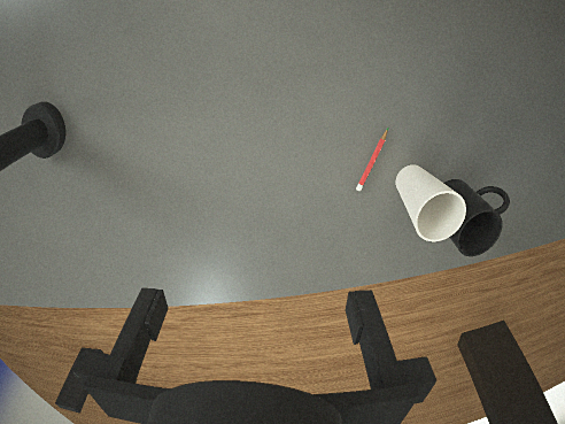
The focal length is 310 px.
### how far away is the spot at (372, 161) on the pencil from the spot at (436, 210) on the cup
About 111 millimetres

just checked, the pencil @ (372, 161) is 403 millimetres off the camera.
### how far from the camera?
403 millimetres

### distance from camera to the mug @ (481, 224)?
About 397 millimetres

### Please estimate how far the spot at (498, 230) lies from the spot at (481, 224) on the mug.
About 42 millimetres

